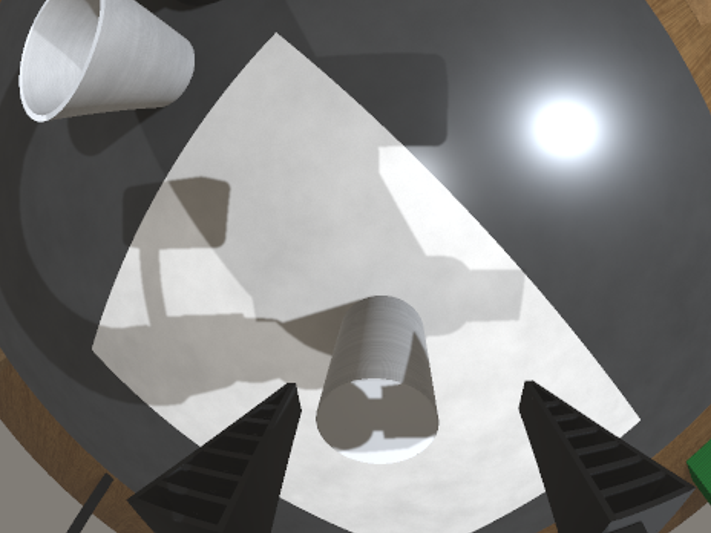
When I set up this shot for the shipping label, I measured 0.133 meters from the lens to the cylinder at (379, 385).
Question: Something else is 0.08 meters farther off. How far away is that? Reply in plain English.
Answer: Going by the figure you gave, it's 0.213 meters.

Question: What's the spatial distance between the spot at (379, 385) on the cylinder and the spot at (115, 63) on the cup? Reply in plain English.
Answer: I get 0.184 meters.

